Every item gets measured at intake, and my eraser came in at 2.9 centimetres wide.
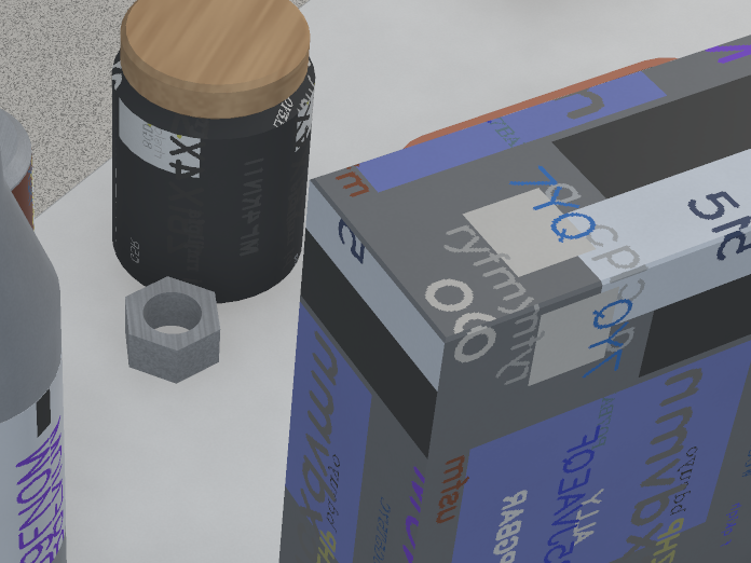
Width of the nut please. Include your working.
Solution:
Distance from the camera ≈ 74.1 cm
Endpoints: (125, 330), (219, 330)
Span in pixels = 219 - 125 = 94 px
Focal length ≈ 2120 px
Real span = distance from the camera · span in pixels / focal length = 74.1 · 94 / 2120 = 3.3 cm
